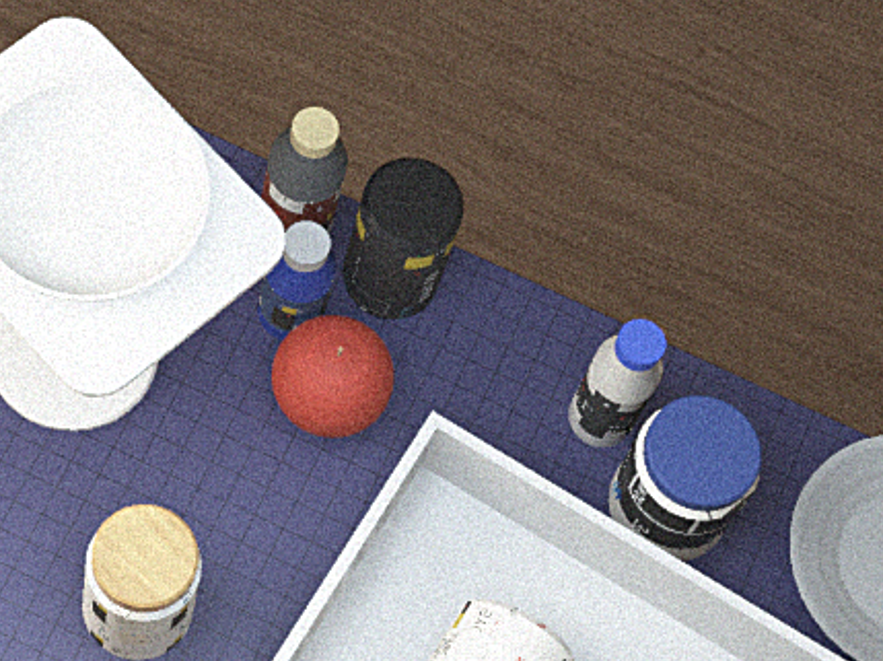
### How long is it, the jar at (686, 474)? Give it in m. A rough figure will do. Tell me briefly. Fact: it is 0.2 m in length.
The overall length of the jar at (686, 474) works out to 0.2 m.

